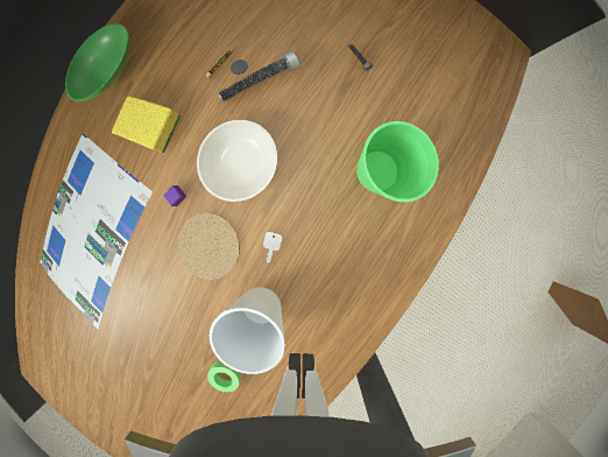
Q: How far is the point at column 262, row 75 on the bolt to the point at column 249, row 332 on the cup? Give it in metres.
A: 0.347 m
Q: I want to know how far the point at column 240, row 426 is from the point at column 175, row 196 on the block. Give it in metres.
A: 0.334 m
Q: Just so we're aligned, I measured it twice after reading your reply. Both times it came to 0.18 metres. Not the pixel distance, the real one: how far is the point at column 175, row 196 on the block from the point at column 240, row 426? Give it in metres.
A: 0.18 m
